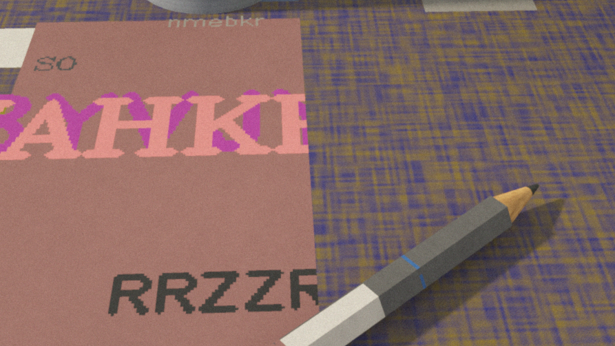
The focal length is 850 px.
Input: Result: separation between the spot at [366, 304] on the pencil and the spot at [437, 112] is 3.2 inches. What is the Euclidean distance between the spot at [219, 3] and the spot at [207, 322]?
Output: It comes to 5 inches.
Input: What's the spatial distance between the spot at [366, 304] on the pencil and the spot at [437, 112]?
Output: It's 3.2 inches.
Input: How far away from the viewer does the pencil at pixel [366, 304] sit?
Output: 6.8 inches from the camera.
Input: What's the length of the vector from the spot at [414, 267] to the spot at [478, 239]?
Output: It comes to 0.8 inches.
